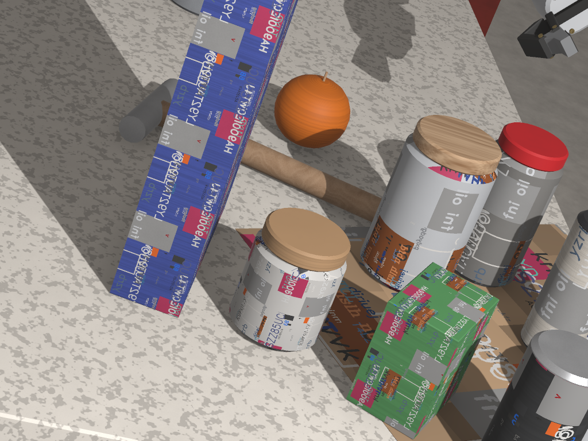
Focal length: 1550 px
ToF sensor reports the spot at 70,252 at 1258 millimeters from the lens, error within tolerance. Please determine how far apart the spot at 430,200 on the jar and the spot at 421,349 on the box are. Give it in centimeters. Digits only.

19.7

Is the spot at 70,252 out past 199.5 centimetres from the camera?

no

